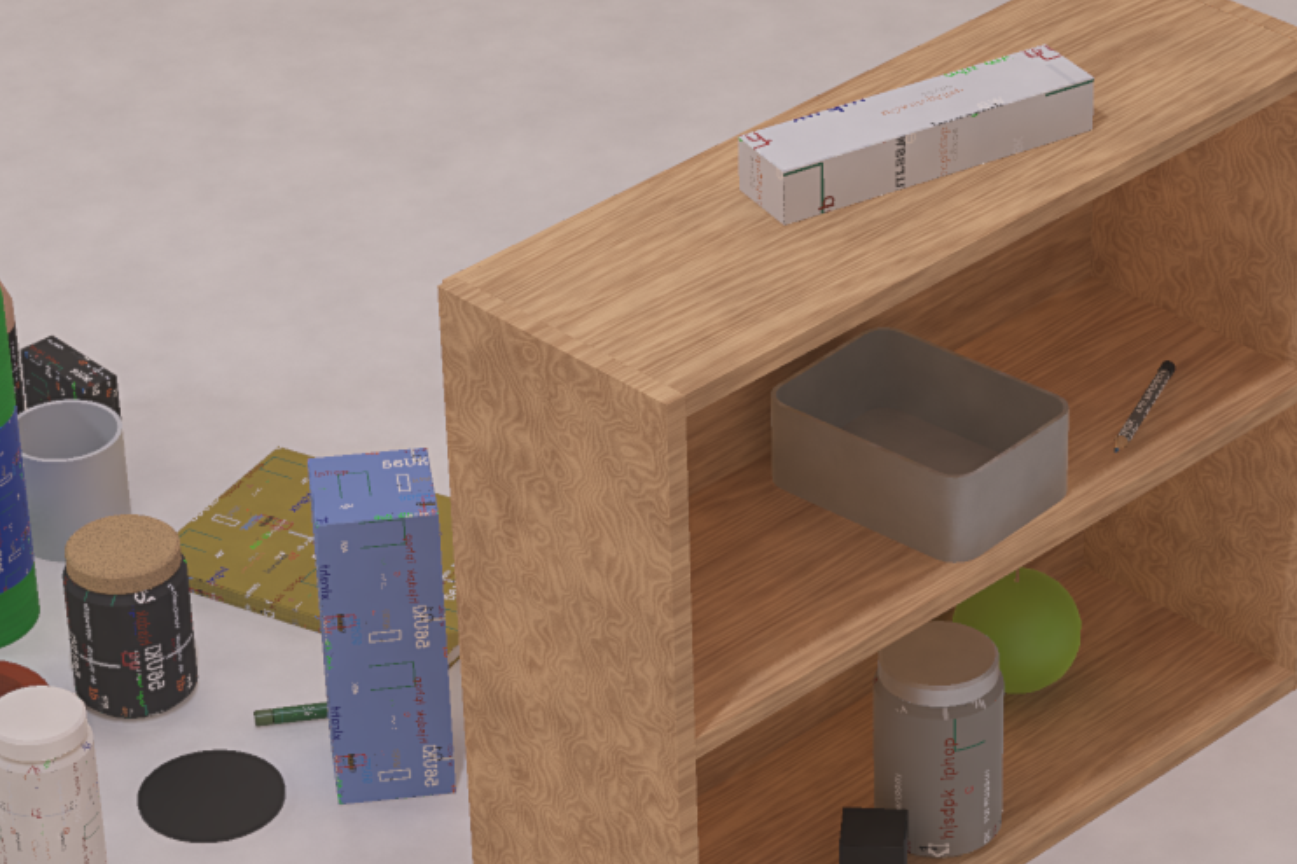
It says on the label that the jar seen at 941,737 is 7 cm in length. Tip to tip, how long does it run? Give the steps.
Actual size ≈ 7.0 cm, as given
Answer: 7.0 cm
